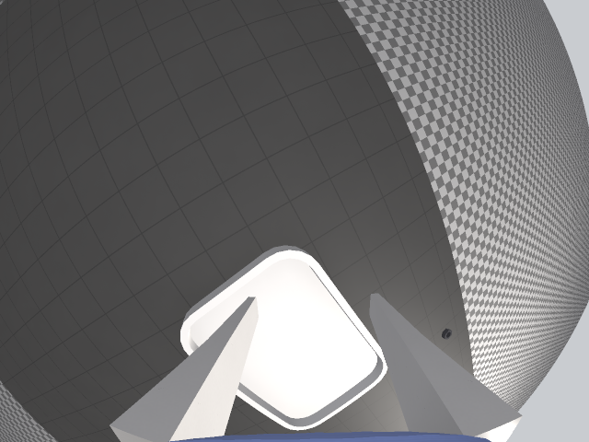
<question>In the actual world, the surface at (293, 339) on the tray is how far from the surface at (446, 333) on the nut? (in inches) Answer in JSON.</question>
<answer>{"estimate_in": 8.1}</answer>
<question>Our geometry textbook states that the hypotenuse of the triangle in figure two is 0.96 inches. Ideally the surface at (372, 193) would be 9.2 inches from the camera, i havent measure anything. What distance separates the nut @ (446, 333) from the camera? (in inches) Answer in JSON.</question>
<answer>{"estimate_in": 10.8}</answer>
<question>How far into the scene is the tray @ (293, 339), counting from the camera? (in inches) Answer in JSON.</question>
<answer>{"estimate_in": 8.9}</answer>
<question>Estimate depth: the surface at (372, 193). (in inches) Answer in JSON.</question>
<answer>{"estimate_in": 9}</answer>
